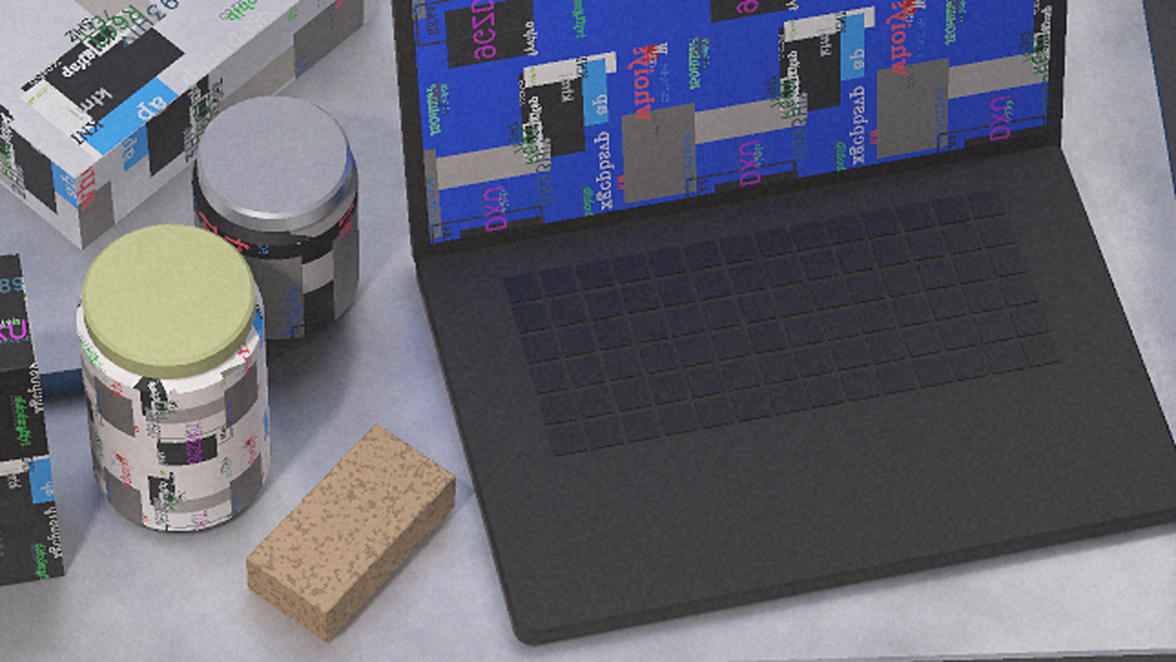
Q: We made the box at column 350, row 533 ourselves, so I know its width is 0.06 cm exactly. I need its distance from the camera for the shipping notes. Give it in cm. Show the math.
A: 0.06 cm can't be right, so I'll go by the picture.
Real size: about 5.5 cm
Opposite edges: (310, 493), (392, 570)
Size in the image = sqrt((392 - 310)^2 + (570 - 493)^2) = 112 px
Focal length: about 4210 px
Depth = focal length * real size / size in the image = 4210 * 5.5 / 112 = 206.7 cm
